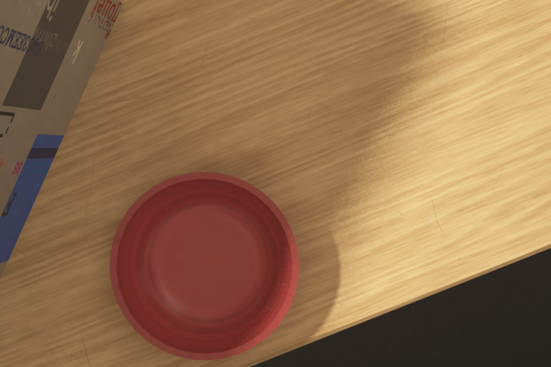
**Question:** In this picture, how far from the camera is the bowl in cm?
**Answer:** 42.2 centimeters

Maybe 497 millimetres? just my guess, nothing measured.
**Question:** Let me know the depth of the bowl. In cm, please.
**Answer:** 42.2 centimeters

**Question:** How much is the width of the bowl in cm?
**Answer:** 8.3 centimeters

